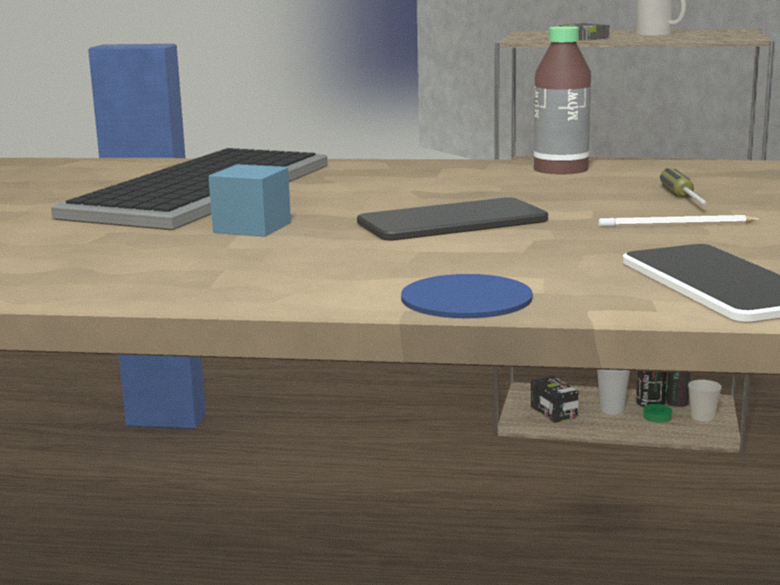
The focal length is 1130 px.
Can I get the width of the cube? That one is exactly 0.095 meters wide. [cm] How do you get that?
True size ≈ 9.5 cm (from the question)
So the width is 9.5 cm.
